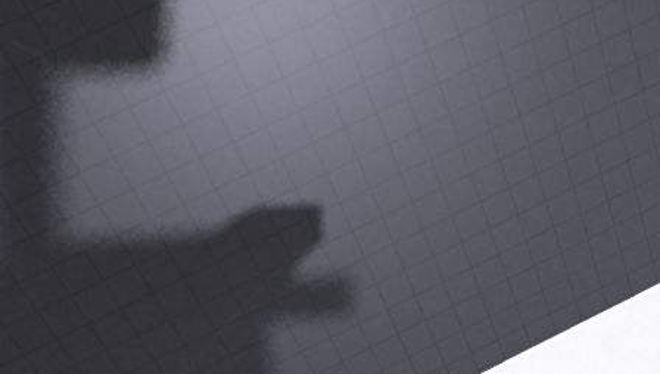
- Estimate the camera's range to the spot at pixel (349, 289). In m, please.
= 0.181
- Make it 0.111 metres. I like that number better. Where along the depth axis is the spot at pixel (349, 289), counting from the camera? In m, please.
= 0.181
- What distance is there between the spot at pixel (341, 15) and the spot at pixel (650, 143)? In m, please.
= 0.095
